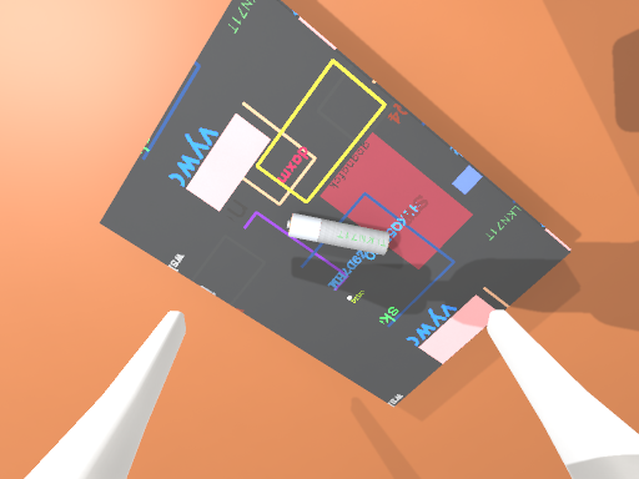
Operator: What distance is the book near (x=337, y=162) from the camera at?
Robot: About 178 mm.
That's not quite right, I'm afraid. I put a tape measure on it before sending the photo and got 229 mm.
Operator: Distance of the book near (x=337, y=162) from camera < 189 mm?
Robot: No.
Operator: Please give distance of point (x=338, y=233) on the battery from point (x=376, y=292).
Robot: About 53 mm.
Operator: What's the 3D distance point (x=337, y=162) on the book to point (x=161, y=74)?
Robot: About 118 mm.
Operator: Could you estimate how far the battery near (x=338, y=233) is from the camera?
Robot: About 232 mm.
